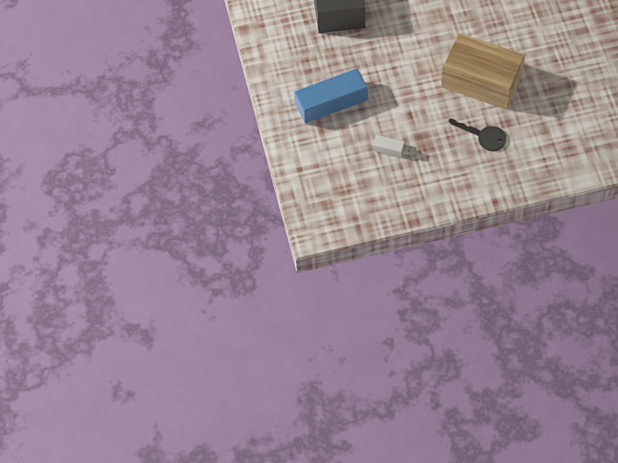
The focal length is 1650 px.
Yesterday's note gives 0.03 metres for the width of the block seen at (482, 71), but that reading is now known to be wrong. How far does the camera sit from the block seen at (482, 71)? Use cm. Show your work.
Physical span ≈ 7.3 cm
Endpoints: (446, 59), (517, 82)
Apparent span = √((517 - 446)² + (82 - 59)²) = 75 px
Distance from the camera = focal length · physical span / apparent span = 1650 · 7.3 / 75 = 160.6 cm
